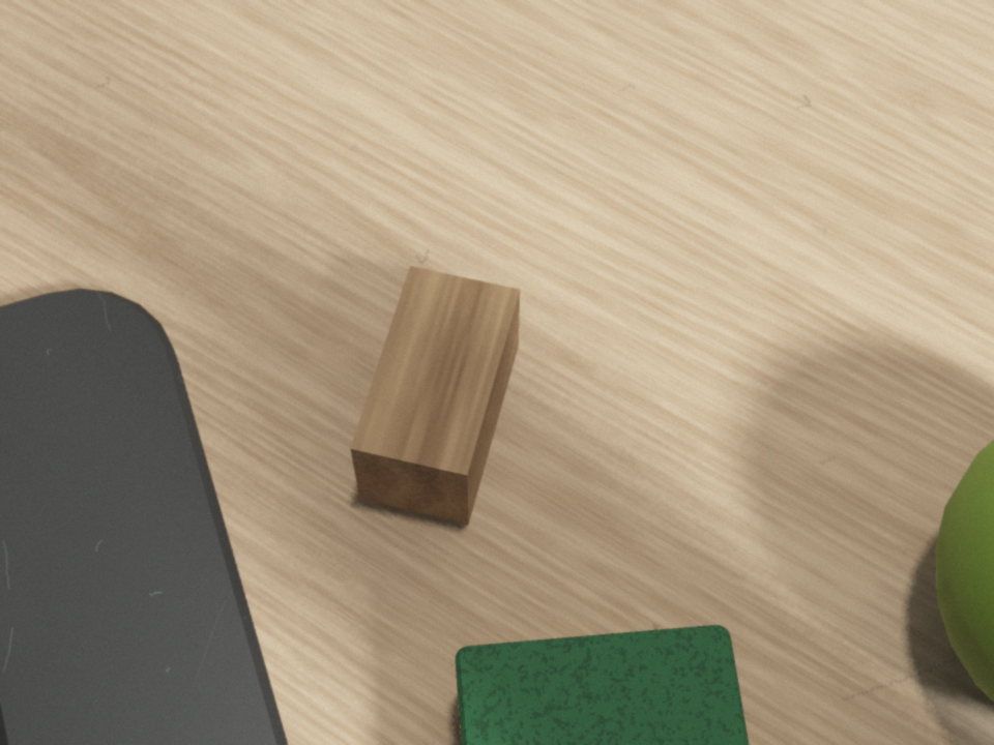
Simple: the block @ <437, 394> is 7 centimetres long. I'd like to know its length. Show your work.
Actual size: about 7.0 cm (as stated)
There's nothing to calculate: the length is 7.0 cm.
